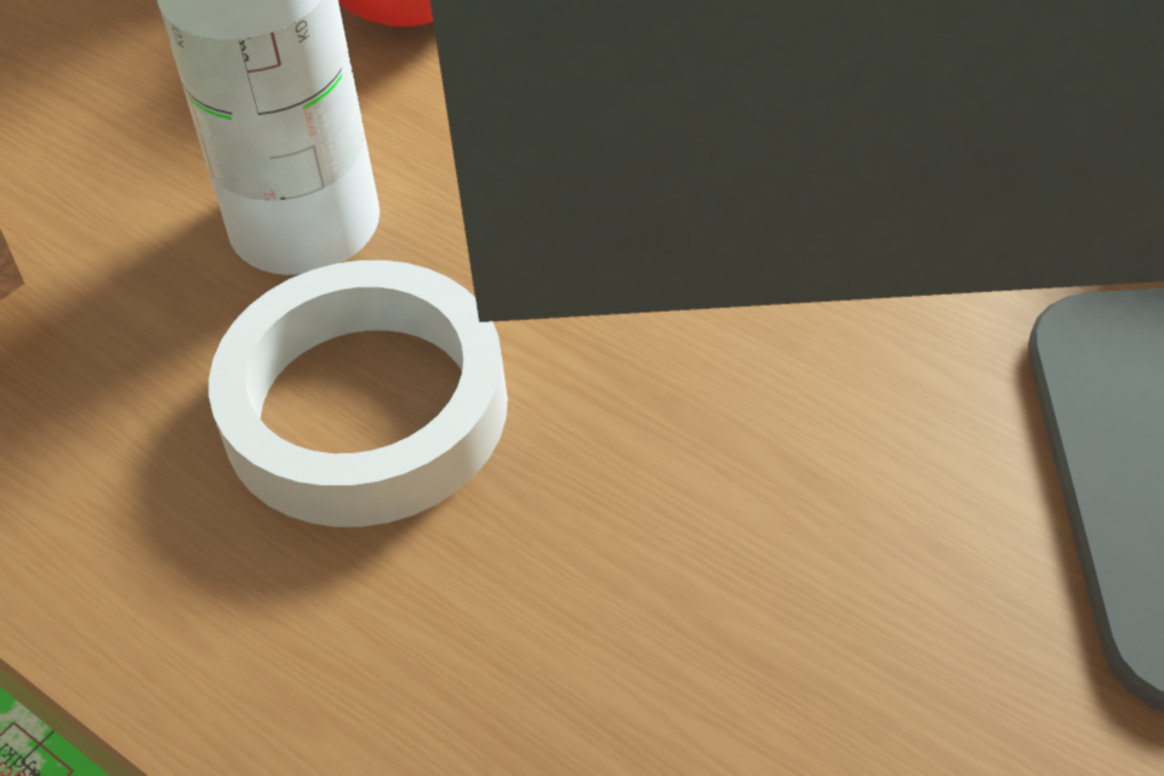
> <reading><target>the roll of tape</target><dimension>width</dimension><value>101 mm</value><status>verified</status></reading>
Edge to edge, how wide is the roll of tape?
No need to estimate: it's 101 mm.
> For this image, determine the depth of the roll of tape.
586 mm.
